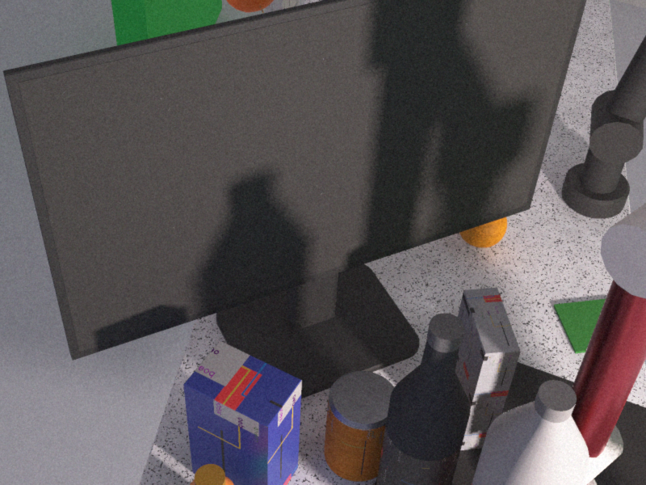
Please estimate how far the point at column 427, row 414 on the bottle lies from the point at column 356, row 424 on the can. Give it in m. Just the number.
0.128
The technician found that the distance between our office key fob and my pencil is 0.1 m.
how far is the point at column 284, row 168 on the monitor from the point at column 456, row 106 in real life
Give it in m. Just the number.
0.203
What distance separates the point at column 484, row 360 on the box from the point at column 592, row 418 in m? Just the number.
0.124
